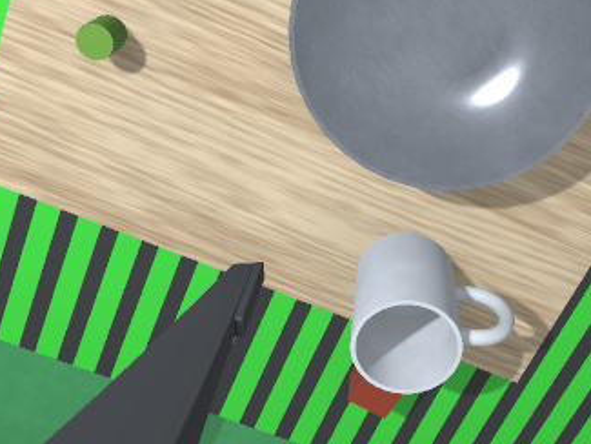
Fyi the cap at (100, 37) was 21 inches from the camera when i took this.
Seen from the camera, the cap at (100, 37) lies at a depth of 21 inches.
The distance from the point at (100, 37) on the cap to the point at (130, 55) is 1.4 inches.
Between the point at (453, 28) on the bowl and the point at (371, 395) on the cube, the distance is 12.3 inches.
